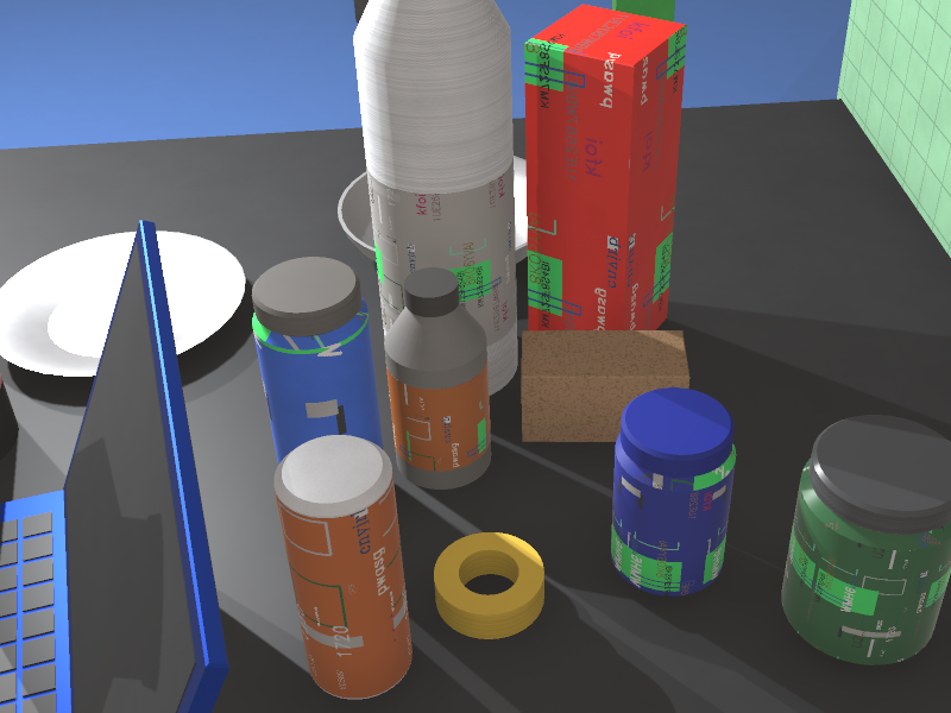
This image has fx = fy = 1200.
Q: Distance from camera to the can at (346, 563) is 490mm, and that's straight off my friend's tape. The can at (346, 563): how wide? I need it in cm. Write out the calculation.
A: Depth: about 49.0 cm (from the question)
Endpoints: (291, 576), (401, 558)
Span in the image = sqrt((401 - 291)^2 + (576 - 558)^2) = 111 px
Physical span = depth * span in the image / focal length = 49.0 * 111 / 1200 = 4.5 cm
